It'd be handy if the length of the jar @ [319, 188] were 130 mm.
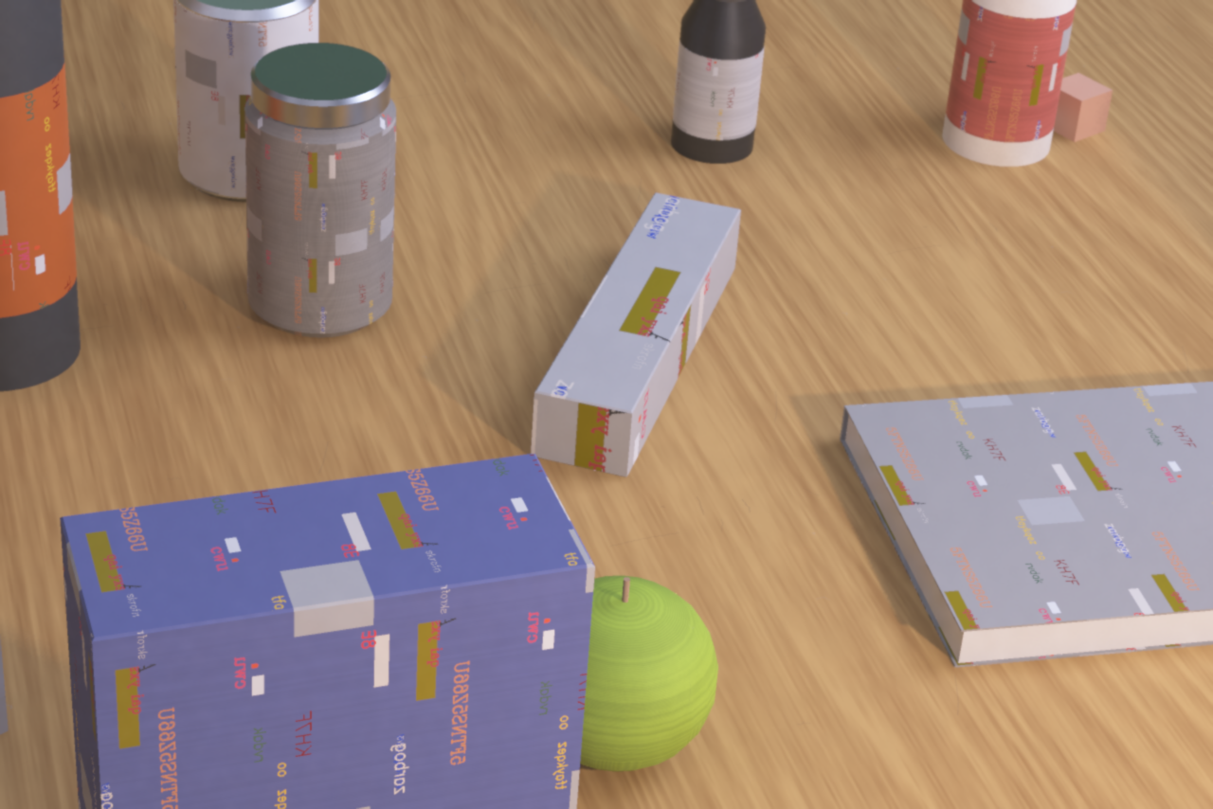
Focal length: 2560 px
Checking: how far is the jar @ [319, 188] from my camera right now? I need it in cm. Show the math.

True size ≈ 14.0 cm
Opposite edges: (320, 43), (320, 336)
Apparent size = 336 - 43 = 293 px
Depth = focal length × true size / apparent size = 2560 × 14.0 / 293 = 122.3 cm
